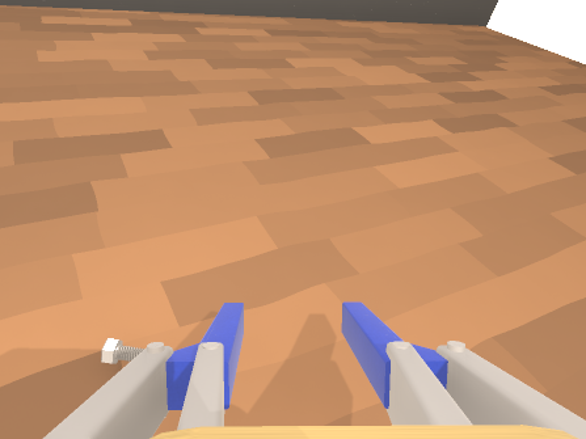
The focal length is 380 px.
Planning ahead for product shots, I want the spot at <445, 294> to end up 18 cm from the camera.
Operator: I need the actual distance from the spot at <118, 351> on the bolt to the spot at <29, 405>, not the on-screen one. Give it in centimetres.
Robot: Approximately 3.4 cm.
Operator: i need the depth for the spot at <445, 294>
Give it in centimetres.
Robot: Approximately 21.2 cm.
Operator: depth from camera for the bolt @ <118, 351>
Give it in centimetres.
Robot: Approximately 14.2 cm.
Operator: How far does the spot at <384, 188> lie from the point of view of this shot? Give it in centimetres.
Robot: Approximately 29.1 cm.
